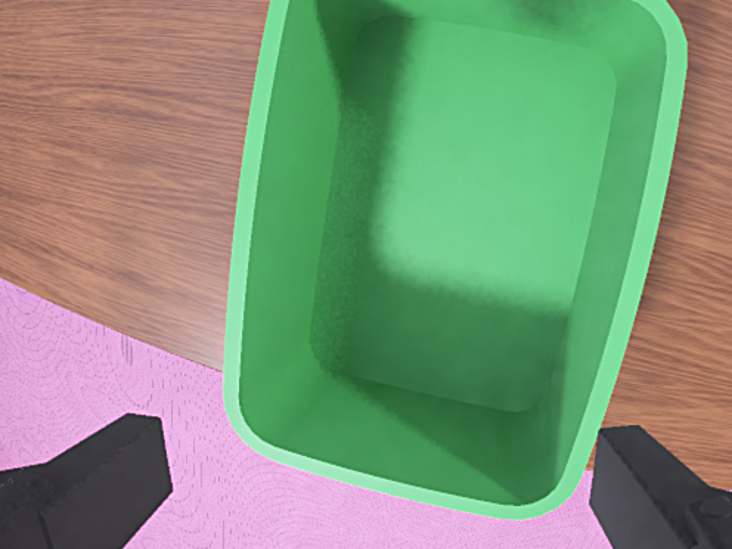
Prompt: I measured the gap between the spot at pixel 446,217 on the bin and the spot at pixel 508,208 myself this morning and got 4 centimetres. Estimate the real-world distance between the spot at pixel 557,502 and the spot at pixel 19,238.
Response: 51 centimetres.

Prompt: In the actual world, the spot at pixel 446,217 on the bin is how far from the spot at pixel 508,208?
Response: 4 centimetres.

